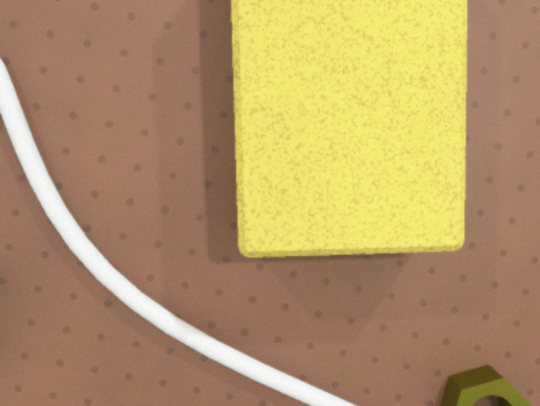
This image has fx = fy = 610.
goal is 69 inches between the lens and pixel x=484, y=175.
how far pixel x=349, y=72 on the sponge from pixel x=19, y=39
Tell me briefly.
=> Straight line: 4.2 inches.
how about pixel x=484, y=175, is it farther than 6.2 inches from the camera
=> Yes.
